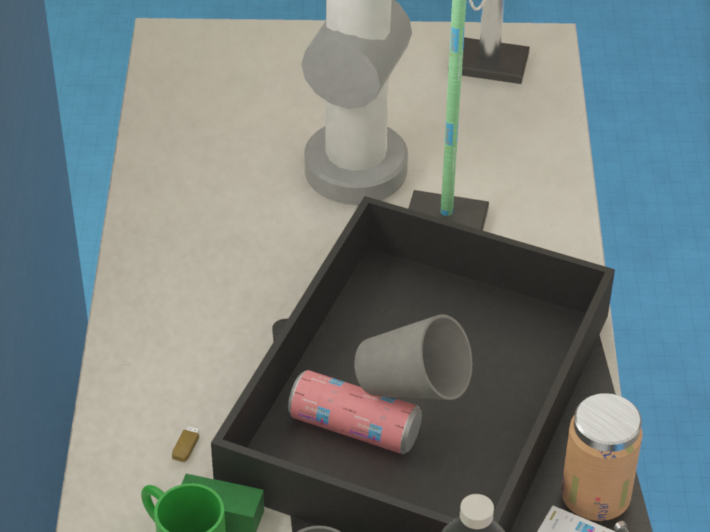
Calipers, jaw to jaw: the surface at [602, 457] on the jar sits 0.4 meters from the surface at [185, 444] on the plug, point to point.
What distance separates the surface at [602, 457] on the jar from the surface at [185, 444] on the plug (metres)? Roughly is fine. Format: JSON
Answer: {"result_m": 0.4}
